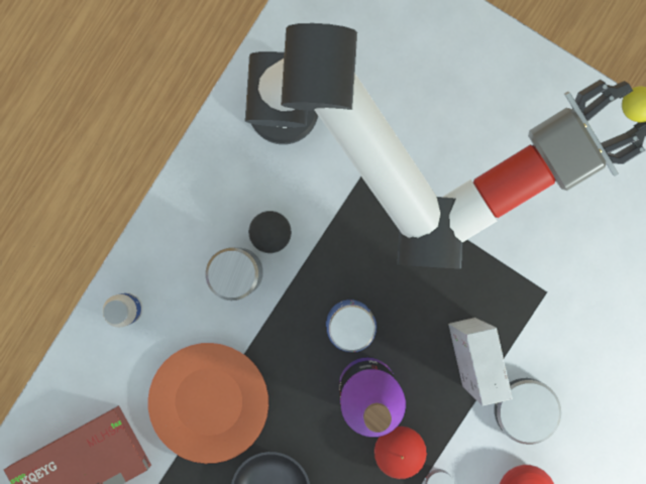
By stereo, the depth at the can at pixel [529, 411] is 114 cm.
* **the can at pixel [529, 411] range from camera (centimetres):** 114
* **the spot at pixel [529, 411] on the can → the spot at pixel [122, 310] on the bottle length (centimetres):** 40
